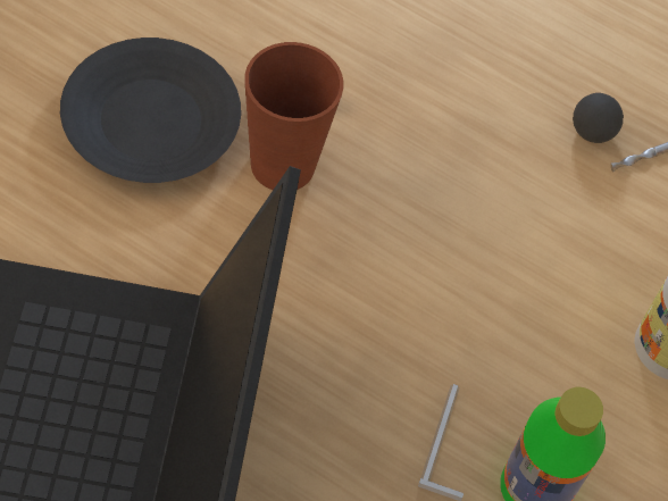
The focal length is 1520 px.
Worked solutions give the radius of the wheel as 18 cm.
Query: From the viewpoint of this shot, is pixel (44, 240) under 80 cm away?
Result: No
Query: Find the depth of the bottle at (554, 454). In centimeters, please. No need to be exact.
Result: 103
